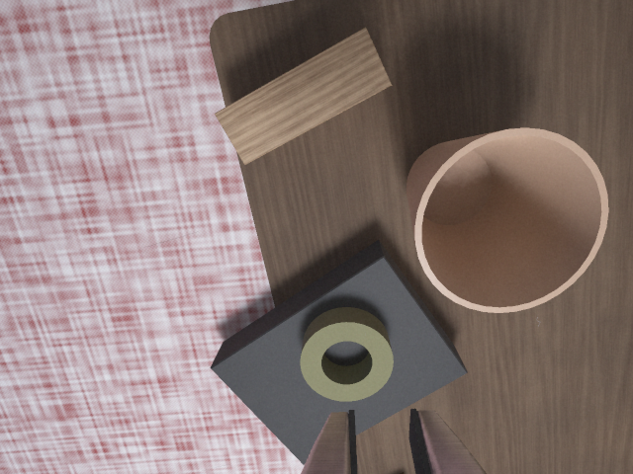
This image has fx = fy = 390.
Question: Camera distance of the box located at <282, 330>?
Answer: ~26.2 cm.

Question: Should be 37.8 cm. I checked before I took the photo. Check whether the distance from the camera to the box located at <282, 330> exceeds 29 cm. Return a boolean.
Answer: True

